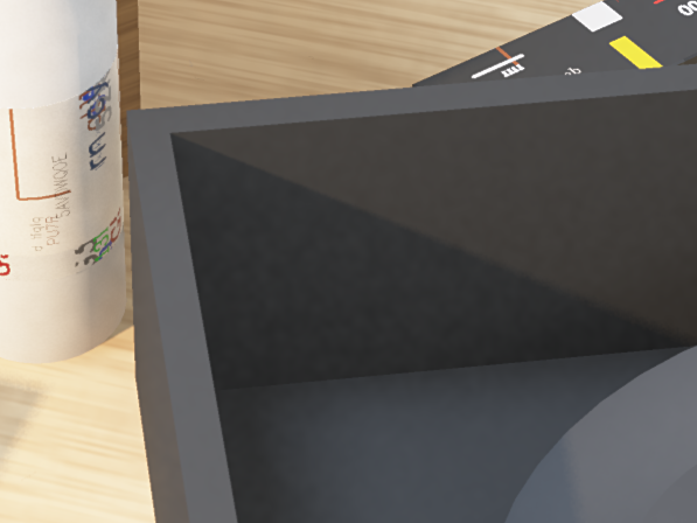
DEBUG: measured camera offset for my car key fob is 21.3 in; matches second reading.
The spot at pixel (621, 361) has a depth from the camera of 28.9 in.
